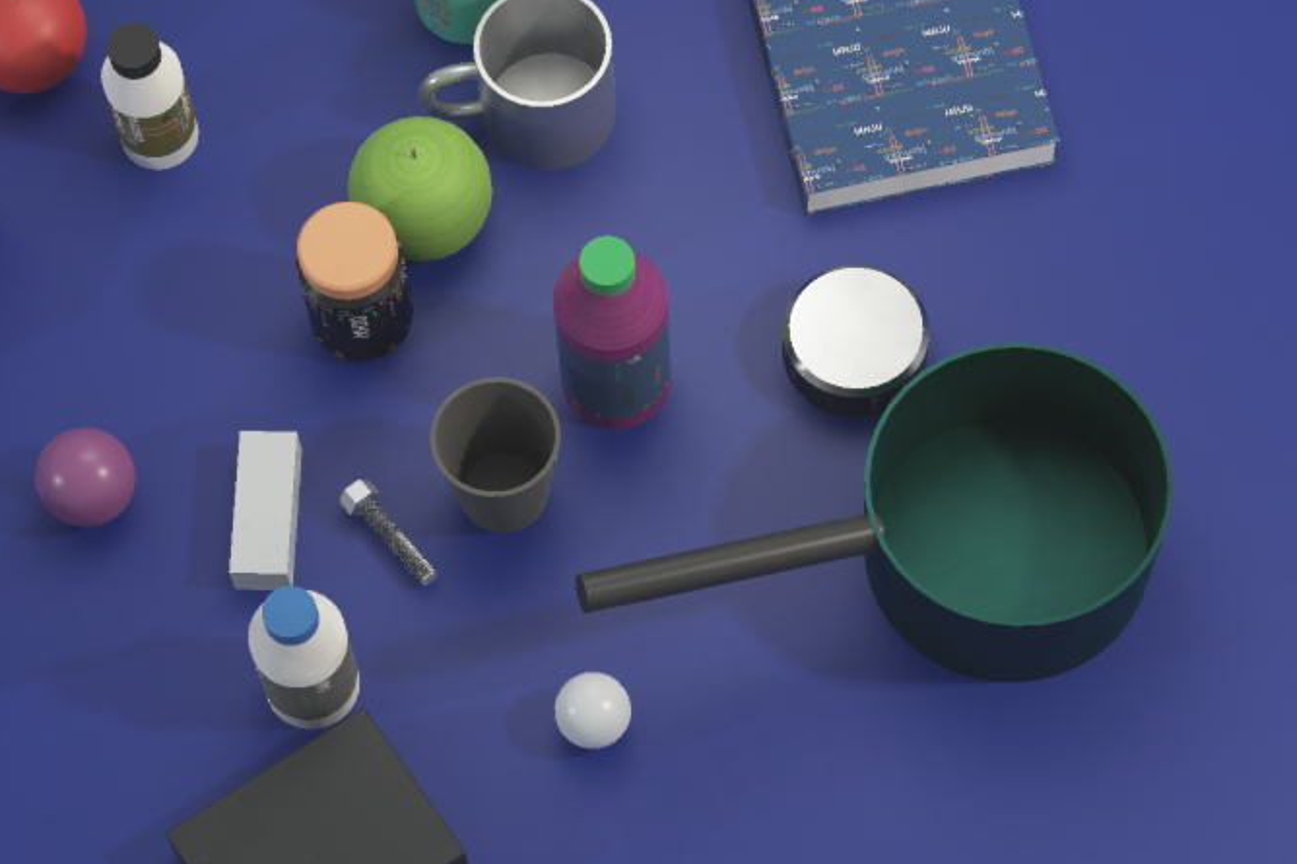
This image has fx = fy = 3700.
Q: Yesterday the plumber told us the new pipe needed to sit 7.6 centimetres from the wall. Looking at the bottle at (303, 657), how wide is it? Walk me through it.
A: Distance from the camera ≈ 202.7 cm
Endpoints: (258, 670), (347, 643)
Apparent size = sqrt((347 - 258)^2 + (670 - 643)^2) = 93 px
Real size = distance from the camera * apparent size / focal length = 202.7 * 93 / 3700 = 5.1 cm
